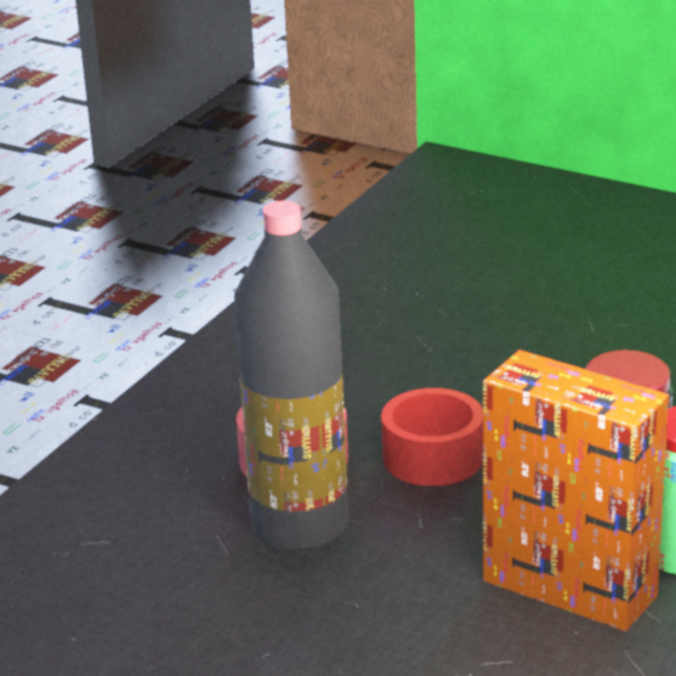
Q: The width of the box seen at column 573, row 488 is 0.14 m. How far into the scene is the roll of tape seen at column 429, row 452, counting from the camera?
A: 1.78 m
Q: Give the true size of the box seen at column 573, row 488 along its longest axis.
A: 0.2 m
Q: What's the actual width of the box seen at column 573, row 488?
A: 0.14 m
